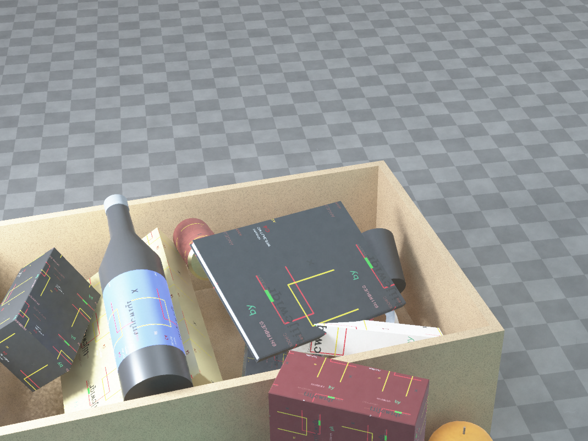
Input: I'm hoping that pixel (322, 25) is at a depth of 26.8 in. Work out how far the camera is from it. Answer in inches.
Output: 89.5 in.
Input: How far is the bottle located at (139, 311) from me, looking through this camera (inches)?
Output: 42.1 in.
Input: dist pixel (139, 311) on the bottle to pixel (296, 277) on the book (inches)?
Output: 8.3 in.
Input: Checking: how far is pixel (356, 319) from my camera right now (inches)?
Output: 46.8 in.
